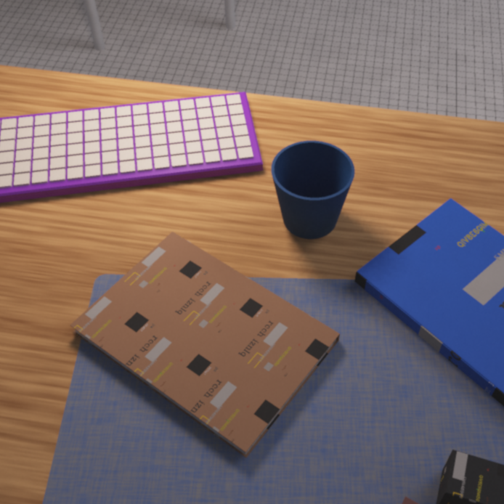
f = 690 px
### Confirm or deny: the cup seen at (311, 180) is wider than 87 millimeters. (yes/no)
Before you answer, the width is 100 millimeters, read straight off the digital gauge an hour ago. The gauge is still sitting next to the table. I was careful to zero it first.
yes

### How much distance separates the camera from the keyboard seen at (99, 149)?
~999 millimeters

